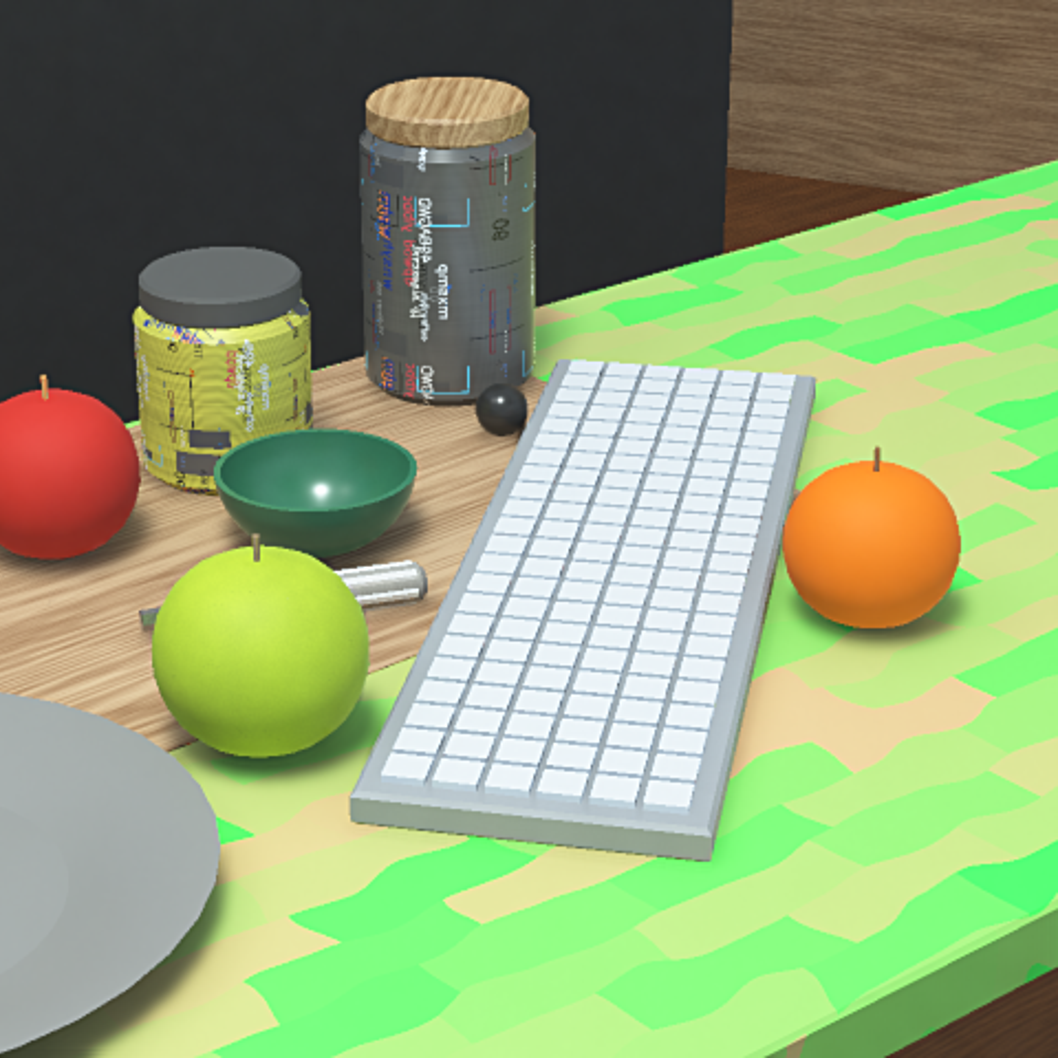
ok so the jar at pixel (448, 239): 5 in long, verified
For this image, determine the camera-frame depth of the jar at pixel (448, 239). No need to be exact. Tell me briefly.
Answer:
It's 38 in away.
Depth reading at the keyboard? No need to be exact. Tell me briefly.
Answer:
32 in.
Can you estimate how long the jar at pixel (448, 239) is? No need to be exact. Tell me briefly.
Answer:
5 in.
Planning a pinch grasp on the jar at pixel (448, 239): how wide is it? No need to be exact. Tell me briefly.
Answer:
3 in
